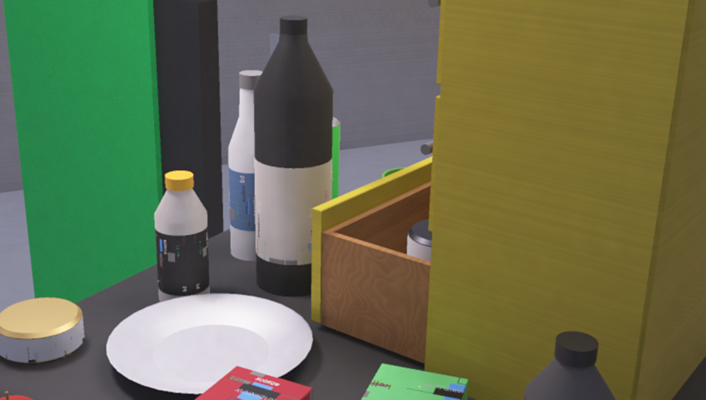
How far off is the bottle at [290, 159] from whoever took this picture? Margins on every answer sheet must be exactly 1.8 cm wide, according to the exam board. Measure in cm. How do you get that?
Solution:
Physical span ≈ 8.5 cm
Edges: (255, 156), (331, 156)
Span in pixels = 331 - 255 = 76 px
Focal length ≈ 930 px
Distance from the camera = focal length × physical span / span in pixels = 930 × 8.5 / 76 = 104.0 cm
